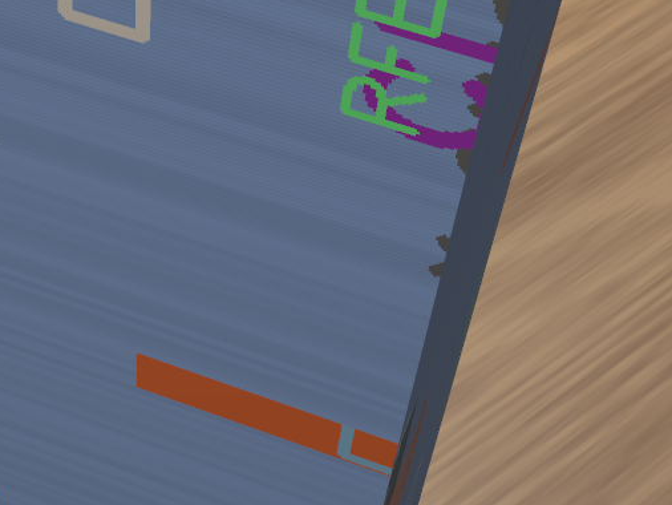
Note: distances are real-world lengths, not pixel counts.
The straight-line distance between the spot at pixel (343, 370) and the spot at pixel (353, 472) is 1.7 cm.
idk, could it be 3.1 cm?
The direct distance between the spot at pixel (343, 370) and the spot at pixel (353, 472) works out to 1.7 cm.
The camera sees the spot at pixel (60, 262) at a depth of 15.4 cm.
